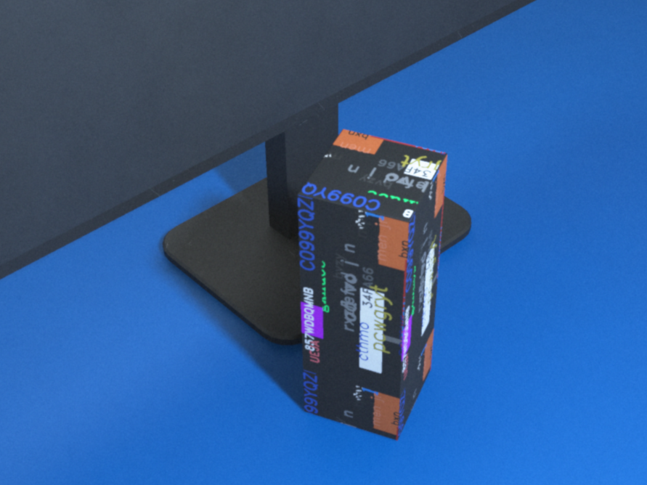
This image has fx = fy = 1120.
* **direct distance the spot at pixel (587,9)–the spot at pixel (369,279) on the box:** 25.9 inches.
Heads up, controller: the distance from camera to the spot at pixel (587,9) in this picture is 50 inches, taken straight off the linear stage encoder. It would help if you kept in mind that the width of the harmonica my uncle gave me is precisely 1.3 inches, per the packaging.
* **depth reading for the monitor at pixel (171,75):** 29.7 inches.
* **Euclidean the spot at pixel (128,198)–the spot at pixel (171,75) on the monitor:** 3.7 inches.
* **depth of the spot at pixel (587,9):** 50 inches.
